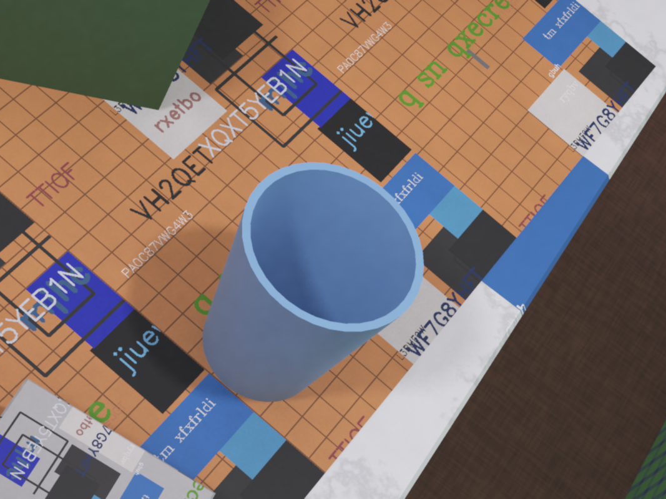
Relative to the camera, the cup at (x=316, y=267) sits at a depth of 57 centimetres.
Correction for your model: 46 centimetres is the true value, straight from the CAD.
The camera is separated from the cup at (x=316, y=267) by 46 centimetres.
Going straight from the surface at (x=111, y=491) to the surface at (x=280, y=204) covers 10 centimetres.
